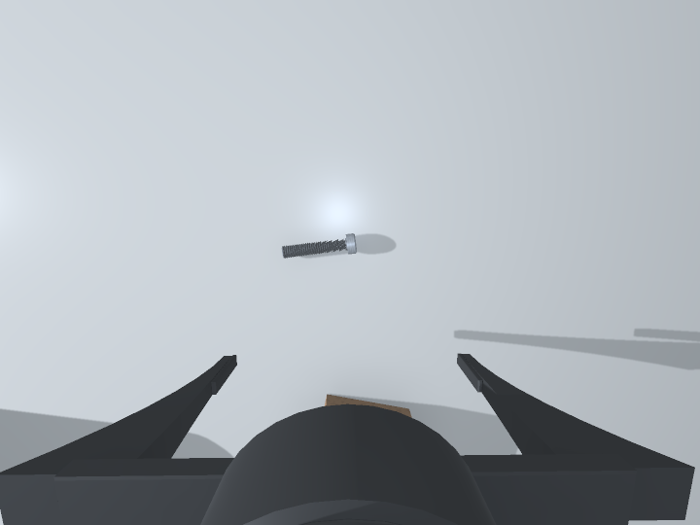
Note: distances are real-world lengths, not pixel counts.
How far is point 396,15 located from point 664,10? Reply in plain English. The segment joining point 396,15 and point 664,10 has a length of 15.4 cm.
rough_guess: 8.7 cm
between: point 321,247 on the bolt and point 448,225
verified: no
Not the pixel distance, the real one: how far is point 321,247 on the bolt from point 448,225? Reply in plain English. A straight line from point 321,247 on the bolt to point 448,225 would be 8.1 cm long.
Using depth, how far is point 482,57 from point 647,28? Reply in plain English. From point 482,57 to point 647,28 it is 9.6 cm.
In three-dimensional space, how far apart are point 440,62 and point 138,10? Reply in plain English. From point 440,62 to point 138,10 it is 17.1 cm.
